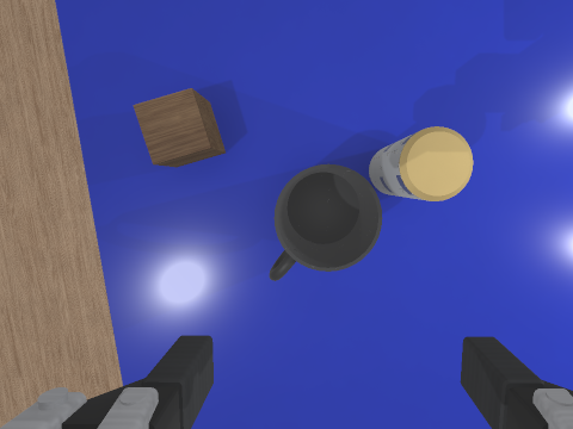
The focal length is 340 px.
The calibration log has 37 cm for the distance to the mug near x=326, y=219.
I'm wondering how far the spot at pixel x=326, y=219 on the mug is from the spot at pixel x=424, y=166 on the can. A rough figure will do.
about 16 cm
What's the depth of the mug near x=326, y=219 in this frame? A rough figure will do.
37 cm
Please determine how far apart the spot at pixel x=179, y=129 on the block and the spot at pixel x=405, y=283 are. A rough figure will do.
about 29 cm
